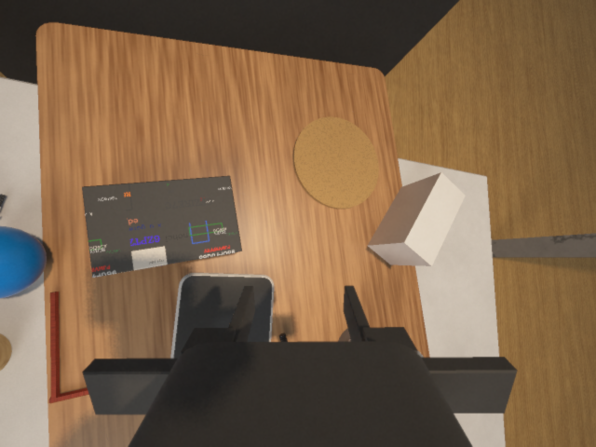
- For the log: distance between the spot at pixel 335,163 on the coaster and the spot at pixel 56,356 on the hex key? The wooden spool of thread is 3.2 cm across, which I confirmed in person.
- 25.9 cm.
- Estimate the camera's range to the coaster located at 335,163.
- 25.8 cm.
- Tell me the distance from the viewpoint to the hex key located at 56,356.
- 17 cm.
